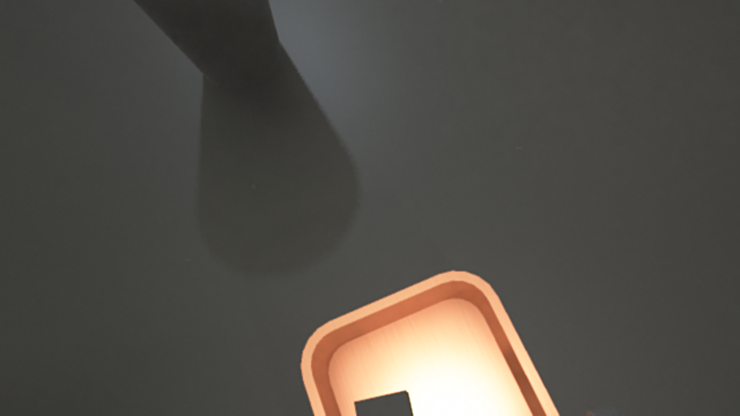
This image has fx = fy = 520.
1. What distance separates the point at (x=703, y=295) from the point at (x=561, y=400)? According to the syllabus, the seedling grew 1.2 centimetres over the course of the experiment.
8 centimetres
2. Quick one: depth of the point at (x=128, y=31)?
34 centimetres
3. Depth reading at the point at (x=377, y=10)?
31.8 centimetres
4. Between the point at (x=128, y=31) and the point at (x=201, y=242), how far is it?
16.5 centimetres
